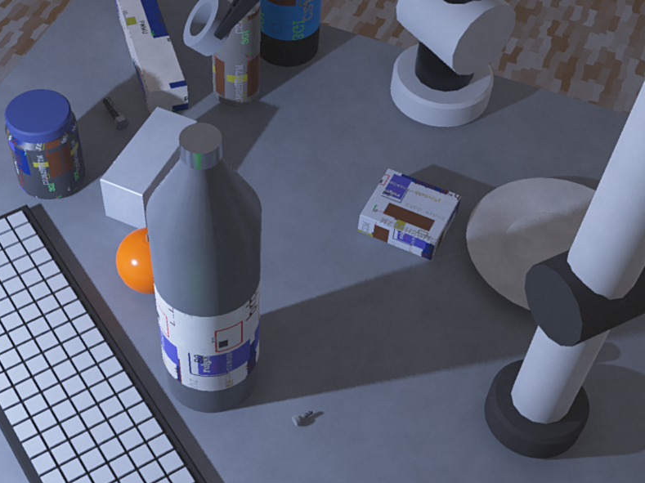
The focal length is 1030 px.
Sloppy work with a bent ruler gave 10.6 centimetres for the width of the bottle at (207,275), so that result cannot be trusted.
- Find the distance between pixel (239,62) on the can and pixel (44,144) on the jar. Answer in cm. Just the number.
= 23.8
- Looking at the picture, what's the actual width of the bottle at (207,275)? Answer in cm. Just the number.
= 8.4
